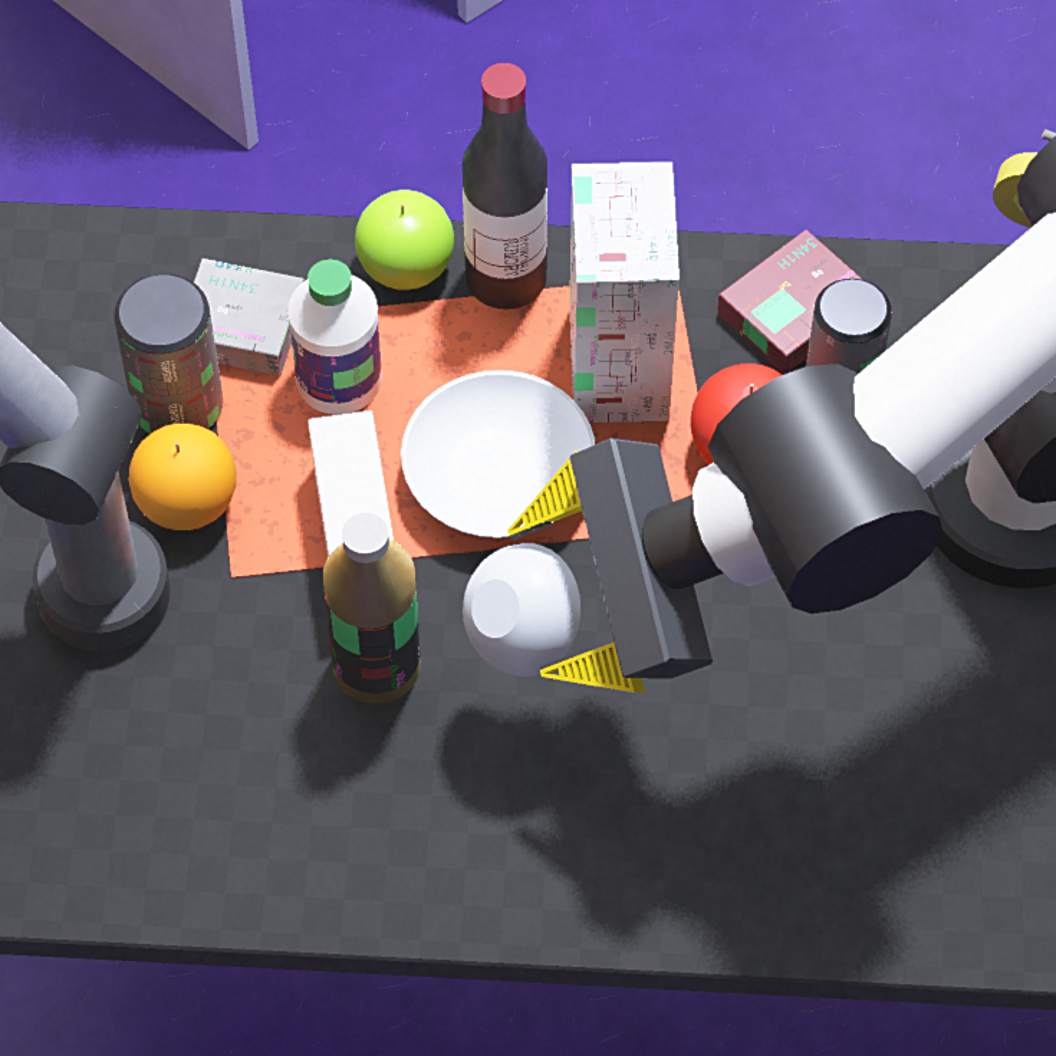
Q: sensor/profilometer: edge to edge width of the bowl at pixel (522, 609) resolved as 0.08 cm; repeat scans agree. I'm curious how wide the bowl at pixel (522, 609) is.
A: 0.08 cm can't be right. It looks like about 0.08 m.
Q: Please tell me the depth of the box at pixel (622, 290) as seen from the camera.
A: 2.22 m
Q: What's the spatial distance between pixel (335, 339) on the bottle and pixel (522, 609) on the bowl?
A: 0.28 m
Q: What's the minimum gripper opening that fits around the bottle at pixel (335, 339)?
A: 0.06 m
